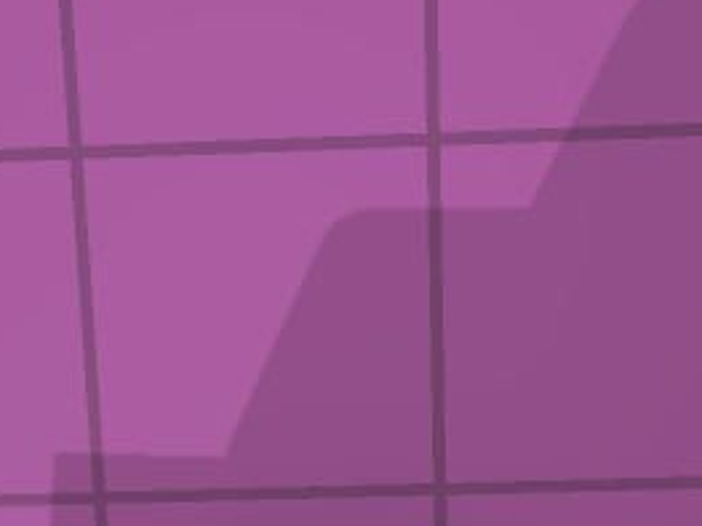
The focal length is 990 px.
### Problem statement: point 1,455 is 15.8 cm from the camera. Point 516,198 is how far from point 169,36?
Straight line: 5.9 cm.

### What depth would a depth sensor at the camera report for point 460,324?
The depth is 15.7 cm.

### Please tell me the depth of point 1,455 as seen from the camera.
15.8 cm from the camera.

